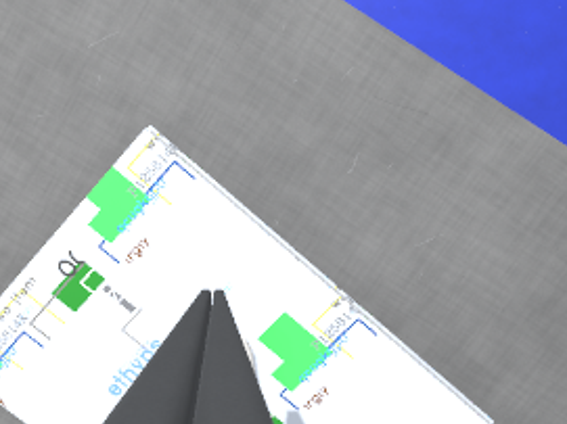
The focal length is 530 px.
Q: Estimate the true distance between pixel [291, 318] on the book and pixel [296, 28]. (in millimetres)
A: 137mm
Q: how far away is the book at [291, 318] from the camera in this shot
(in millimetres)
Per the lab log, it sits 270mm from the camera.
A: 270mm
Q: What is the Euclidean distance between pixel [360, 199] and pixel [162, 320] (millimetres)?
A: 116mm
